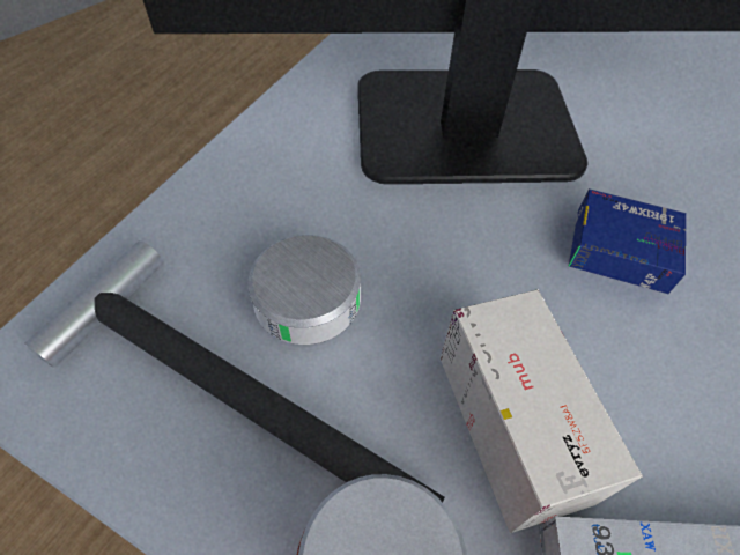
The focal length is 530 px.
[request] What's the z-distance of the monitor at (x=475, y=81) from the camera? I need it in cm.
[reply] 47.6 centimetres.
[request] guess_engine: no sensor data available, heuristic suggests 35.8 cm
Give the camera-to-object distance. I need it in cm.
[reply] 47.6 centimetres.
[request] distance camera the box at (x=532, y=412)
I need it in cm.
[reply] 30.4 centimetres.
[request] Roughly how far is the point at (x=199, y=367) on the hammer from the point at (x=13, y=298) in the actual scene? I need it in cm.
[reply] 147.7 centimetres.
